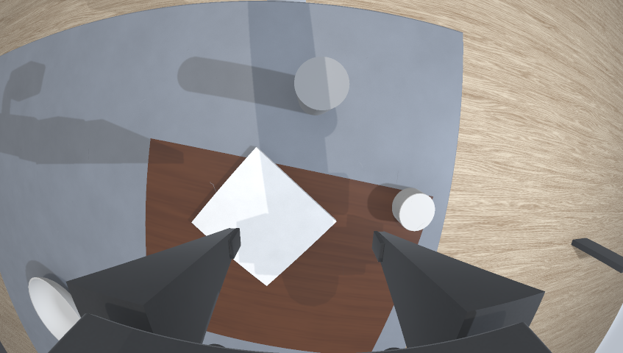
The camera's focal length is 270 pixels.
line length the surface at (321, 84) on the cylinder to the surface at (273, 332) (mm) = 280
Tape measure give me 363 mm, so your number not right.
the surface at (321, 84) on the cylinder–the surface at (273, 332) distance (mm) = 363
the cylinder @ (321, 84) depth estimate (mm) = 191
